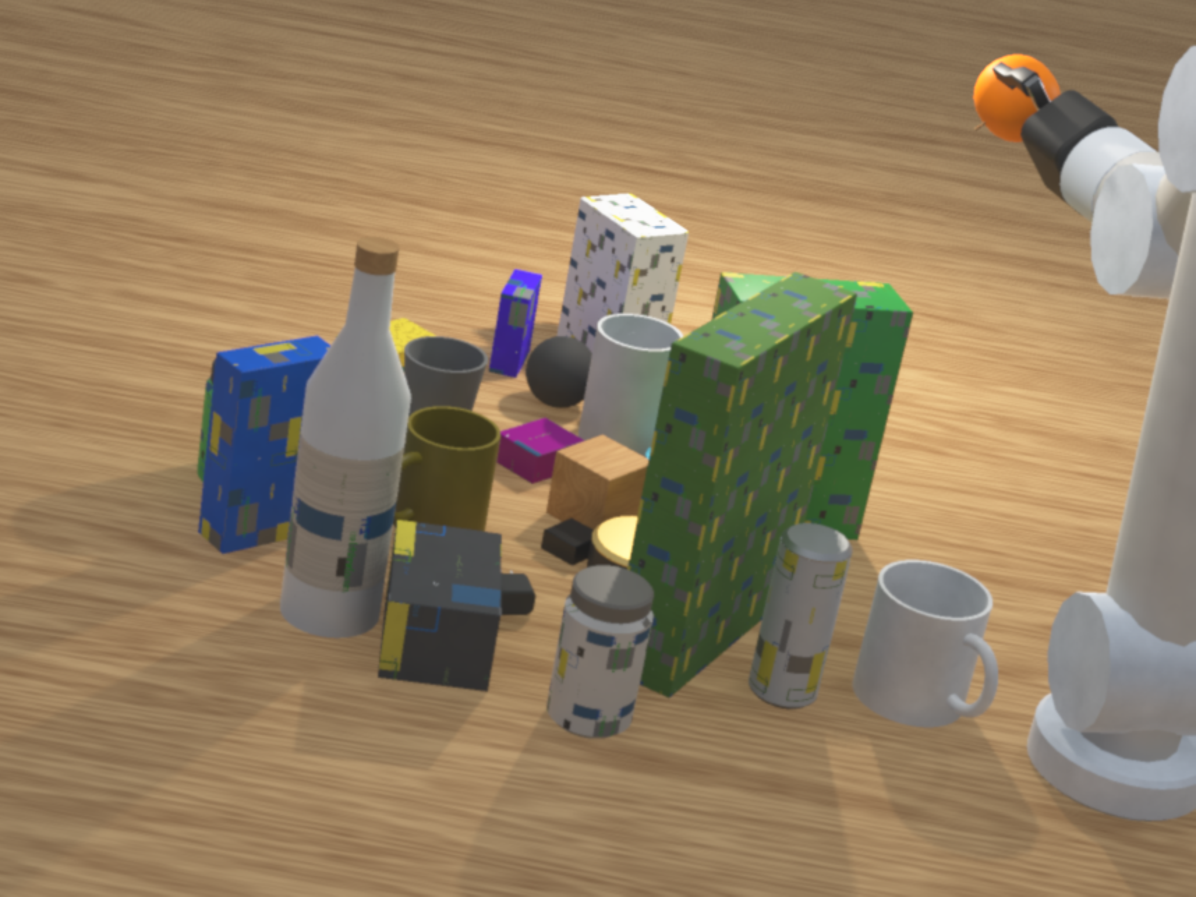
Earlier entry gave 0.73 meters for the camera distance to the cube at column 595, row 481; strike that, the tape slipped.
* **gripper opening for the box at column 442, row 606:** 0.08 meters
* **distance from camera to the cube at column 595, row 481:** 1.86 meters
